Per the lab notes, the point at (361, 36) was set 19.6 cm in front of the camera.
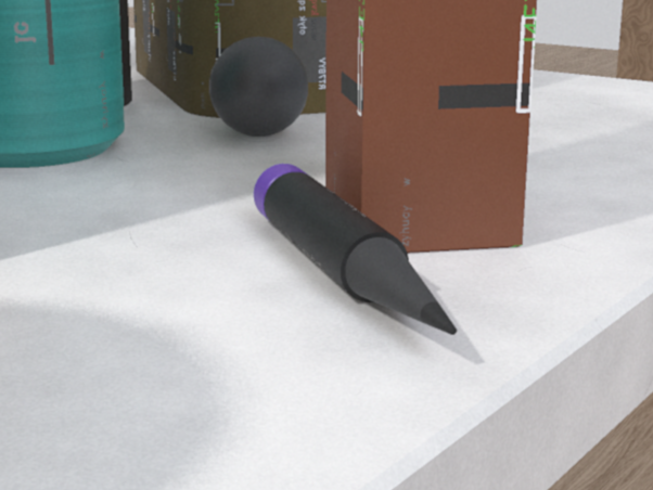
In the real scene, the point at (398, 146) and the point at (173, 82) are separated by 15.5 cm, point to point.
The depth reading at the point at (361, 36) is 19.6 cm.
